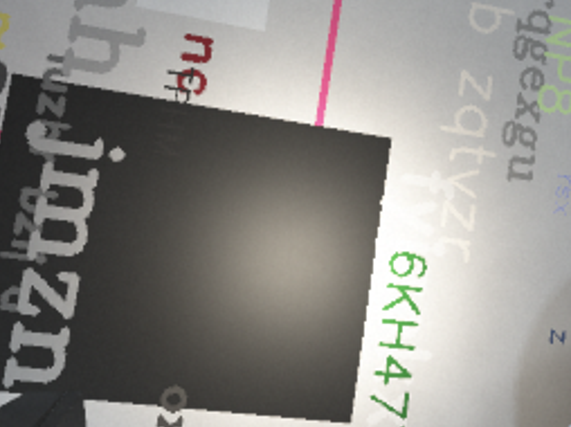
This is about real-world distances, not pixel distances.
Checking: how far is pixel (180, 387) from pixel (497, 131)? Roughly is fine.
11 cm

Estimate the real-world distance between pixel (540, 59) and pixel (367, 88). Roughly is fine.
5 cm

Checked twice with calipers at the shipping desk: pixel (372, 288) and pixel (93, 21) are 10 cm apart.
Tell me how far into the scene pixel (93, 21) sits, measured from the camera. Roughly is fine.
19 cm

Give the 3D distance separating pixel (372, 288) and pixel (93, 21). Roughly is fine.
10 cm

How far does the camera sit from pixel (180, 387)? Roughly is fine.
19 cm

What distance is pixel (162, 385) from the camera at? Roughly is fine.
19 cm

